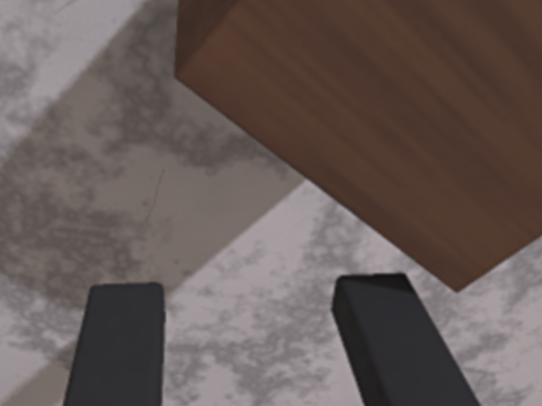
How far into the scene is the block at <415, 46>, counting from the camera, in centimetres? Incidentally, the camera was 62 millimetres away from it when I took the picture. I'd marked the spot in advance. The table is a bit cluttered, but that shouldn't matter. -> 6.2 cm
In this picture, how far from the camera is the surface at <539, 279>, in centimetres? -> 18 cm
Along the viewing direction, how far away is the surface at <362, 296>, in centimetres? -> 9.2 cm
